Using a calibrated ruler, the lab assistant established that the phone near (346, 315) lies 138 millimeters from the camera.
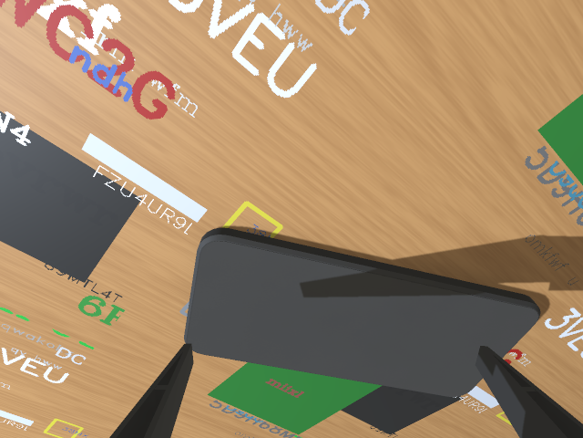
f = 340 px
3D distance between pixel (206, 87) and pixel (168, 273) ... 76 millimeters
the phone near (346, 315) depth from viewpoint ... 138 millimeters
